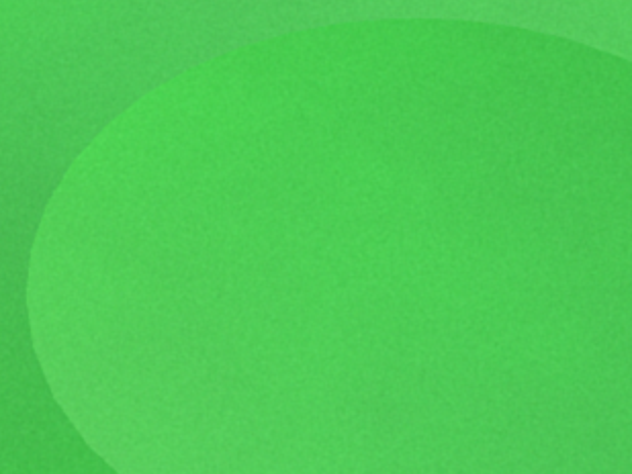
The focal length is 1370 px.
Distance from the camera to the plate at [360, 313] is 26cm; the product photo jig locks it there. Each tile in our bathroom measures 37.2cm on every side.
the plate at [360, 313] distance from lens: 26cm.
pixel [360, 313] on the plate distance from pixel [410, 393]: 2.2cm.
